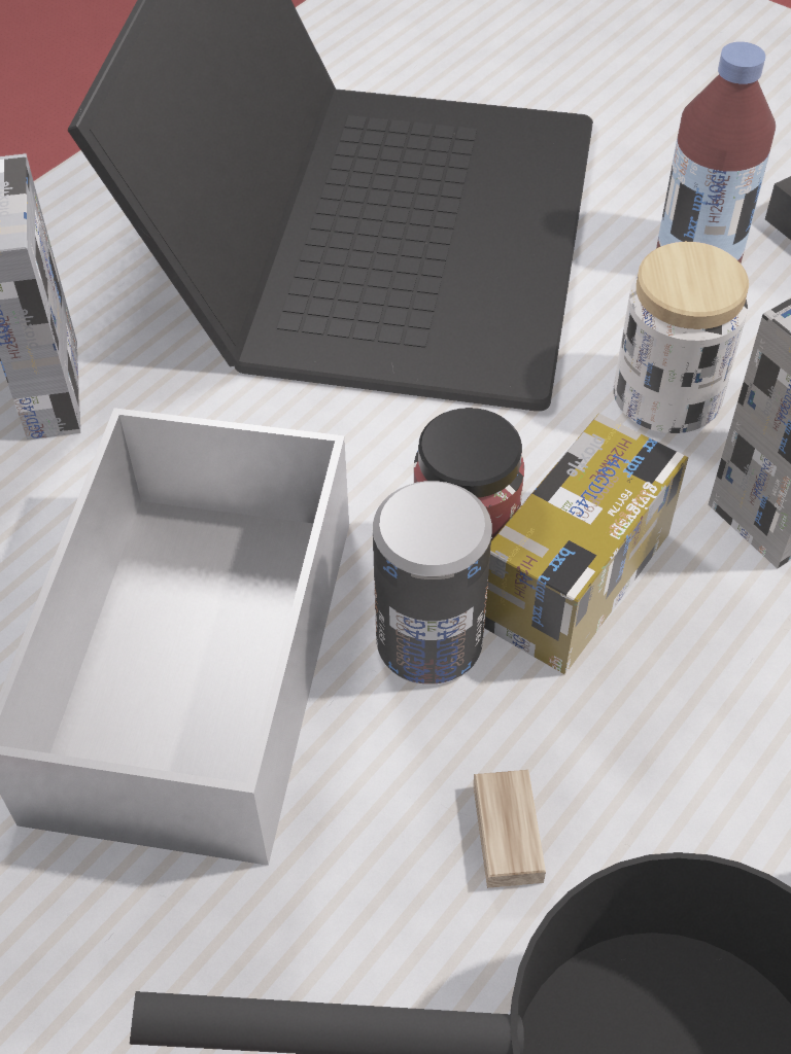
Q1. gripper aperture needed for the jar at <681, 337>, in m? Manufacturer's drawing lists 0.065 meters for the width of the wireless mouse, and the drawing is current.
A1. about 0.074 meters

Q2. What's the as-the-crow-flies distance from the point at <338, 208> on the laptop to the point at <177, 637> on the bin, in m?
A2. about 0.411 meters

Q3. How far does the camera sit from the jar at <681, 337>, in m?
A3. about 0.857 meters

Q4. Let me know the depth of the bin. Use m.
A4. about 0.832 meters

